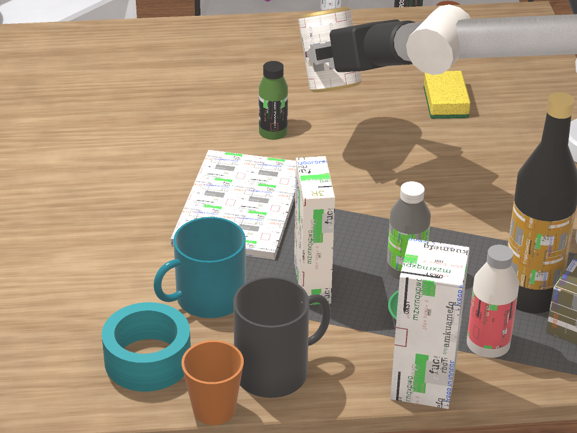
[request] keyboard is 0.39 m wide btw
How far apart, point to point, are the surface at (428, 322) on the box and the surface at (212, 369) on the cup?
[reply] 0.26 m
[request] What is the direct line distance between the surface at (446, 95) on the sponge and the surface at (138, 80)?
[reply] 0.49 m
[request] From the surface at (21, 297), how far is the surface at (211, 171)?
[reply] 0.35 m
